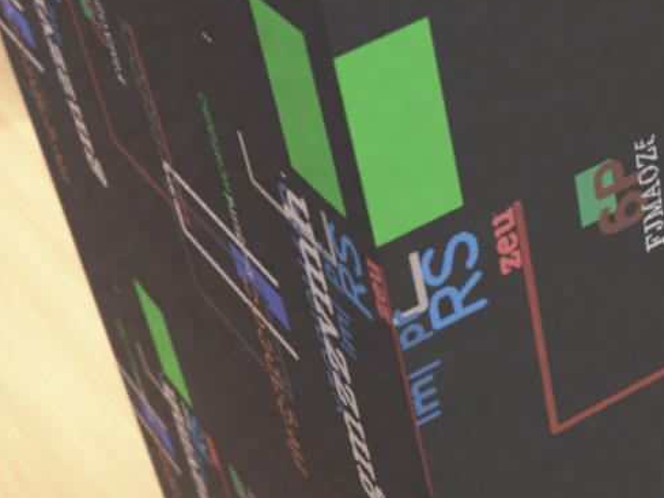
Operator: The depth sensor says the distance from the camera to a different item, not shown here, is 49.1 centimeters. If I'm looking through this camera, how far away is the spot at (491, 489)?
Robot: Its depth is about 19.2 centimeters.
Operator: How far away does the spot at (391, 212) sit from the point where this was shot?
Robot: Looks like 16.8 centimeters.
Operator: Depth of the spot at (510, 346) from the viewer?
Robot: Its depth is about 18.4 centimeters.
